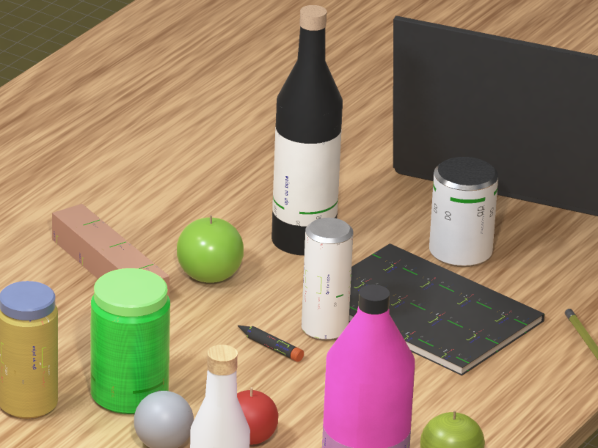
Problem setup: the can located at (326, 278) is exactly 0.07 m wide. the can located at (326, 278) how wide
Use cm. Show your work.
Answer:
True span ≈ 7.0 cm (your figure)
There's nothing to calculate: the width is 7.0 cm.
